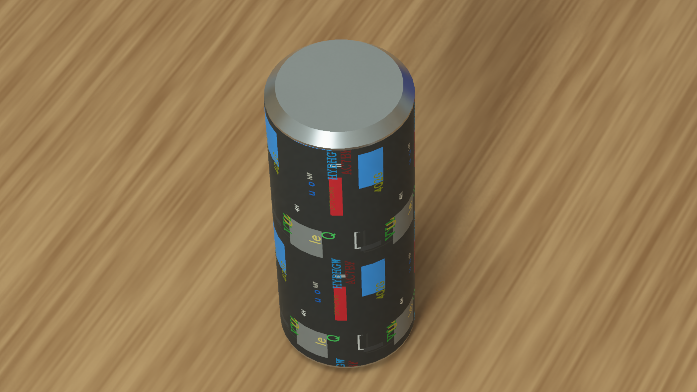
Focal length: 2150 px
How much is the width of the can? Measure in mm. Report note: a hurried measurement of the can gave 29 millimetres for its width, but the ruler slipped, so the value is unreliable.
52 millimetres.
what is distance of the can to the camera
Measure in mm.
758 millimetres.
